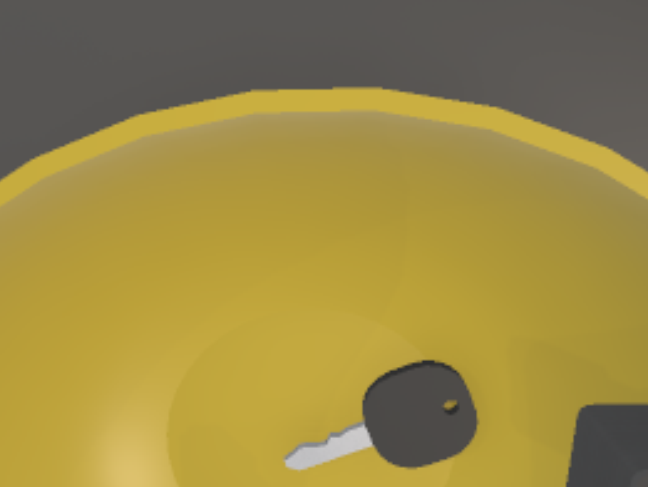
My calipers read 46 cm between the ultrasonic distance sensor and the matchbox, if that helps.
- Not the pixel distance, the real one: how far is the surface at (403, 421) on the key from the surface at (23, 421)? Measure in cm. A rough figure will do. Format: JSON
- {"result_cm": 10}
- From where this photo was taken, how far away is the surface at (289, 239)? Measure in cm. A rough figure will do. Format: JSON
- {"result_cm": 19}
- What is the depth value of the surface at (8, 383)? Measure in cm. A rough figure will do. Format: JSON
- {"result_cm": 18}
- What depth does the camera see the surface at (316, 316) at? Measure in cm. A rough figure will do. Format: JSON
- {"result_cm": 20}
